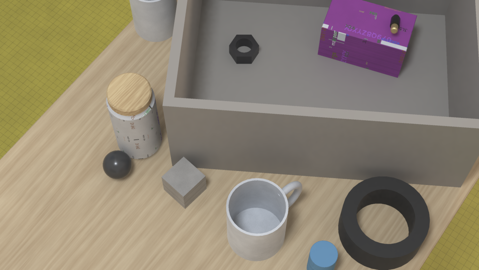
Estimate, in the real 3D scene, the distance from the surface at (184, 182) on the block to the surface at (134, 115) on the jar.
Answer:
roughly 4.6 in
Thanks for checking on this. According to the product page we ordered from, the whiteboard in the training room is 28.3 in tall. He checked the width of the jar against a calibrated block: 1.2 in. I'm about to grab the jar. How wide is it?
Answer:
1.2 in
